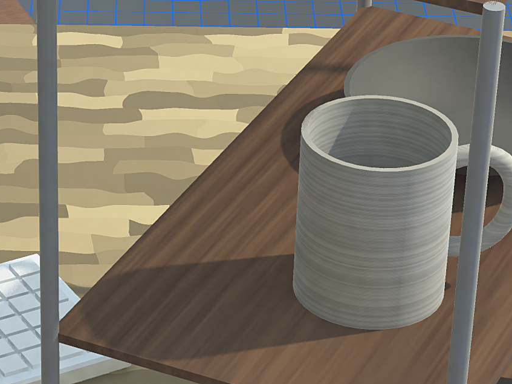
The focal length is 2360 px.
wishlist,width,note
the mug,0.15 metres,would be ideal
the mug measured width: 0.072 metres
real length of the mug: 0.112 metres
